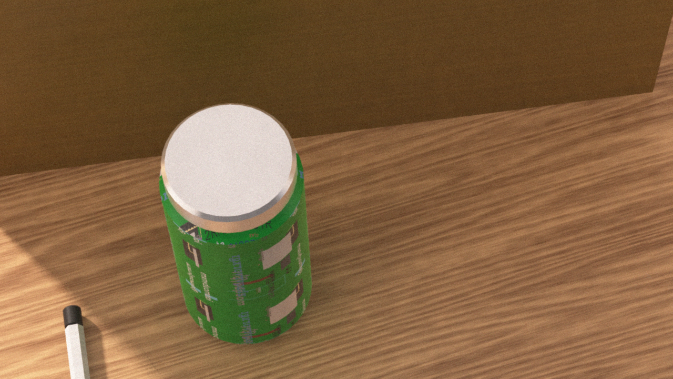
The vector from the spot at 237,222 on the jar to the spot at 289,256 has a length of 6 cm.
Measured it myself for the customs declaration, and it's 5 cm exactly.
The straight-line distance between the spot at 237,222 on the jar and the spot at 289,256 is 5 cm.
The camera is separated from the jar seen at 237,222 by 70 cm.
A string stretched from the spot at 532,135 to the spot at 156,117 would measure 18 cm.
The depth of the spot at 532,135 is 85 cm.
